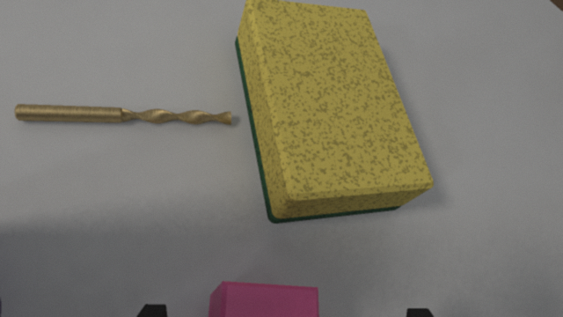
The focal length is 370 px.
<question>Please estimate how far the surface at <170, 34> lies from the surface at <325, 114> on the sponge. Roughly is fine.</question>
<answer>10 centimetres</answer>
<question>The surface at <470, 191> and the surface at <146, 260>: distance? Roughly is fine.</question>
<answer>17 centimetres</answer>
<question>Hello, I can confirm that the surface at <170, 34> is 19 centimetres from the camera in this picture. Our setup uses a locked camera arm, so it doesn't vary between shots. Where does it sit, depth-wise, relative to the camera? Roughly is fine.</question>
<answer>19 centimetres</answer>
